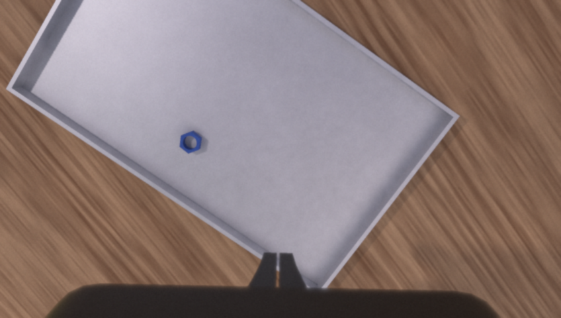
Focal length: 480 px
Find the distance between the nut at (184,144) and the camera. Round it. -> Approximately 24 centimeters
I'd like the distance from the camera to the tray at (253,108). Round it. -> Approximately 23 centimeters
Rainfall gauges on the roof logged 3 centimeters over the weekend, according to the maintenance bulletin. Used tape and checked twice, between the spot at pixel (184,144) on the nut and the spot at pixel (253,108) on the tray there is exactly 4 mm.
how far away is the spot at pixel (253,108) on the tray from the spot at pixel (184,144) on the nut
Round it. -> About 4 centimeters, going by the photo. Is 4 mm a typo?
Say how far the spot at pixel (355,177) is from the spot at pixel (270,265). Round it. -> Approximately 11 centimeters
